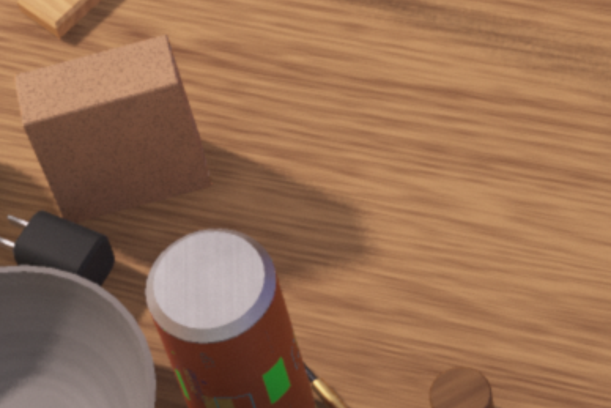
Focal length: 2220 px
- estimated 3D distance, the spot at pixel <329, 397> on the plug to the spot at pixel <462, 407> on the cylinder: 6.7 centimeters
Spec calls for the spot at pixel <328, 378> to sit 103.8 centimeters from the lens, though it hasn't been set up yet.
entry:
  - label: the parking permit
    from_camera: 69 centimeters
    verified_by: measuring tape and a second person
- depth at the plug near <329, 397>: 99.3 centimeters
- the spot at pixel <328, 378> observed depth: 100.6 centimeters
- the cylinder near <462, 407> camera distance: 95.8 centimeters
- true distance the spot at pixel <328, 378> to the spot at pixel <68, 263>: 13.3 centimeters
